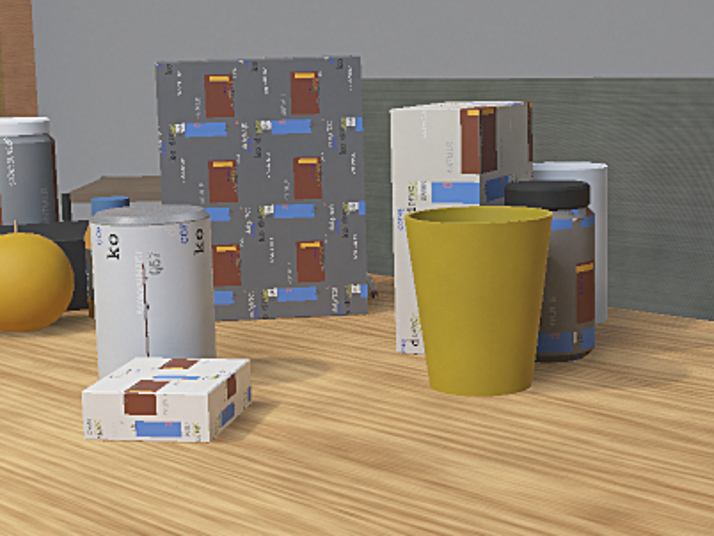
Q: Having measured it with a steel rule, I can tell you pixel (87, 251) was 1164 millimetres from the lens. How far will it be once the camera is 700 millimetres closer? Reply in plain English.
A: That comes to 464 millimetres.
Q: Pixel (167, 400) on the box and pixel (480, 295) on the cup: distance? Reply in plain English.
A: Straight-line distance, pixel (167, 400) on the box to pixel (480, 295) on the cup: 194 millimetres.
